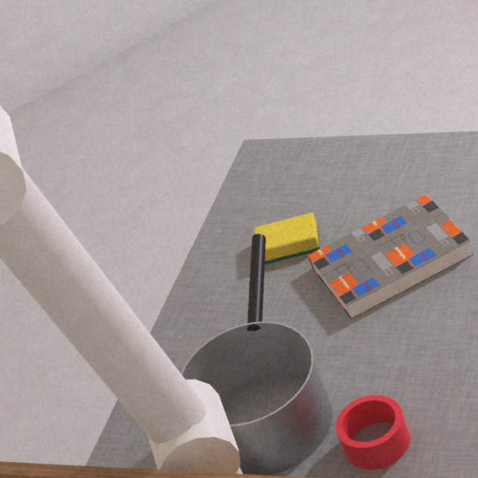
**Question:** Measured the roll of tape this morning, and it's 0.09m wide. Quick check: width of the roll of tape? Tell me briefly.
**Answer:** 0.09m

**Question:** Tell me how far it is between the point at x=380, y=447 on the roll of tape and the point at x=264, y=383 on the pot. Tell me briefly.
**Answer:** Straight line: 0.26m.

